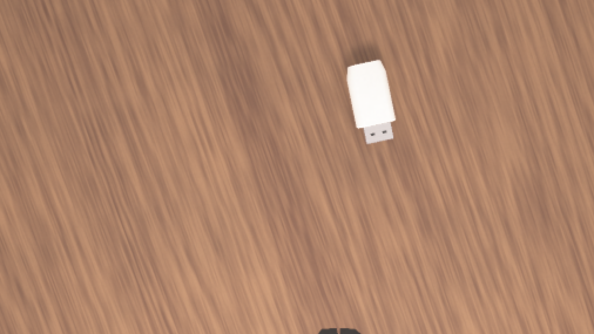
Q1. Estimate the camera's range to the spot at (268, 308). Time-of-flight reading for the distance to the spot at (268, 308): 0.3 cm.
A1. About 0.3 m, going by the photo. Is 0.3 cm a typo?

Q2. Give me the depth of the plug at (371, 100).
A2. 0.286 m.

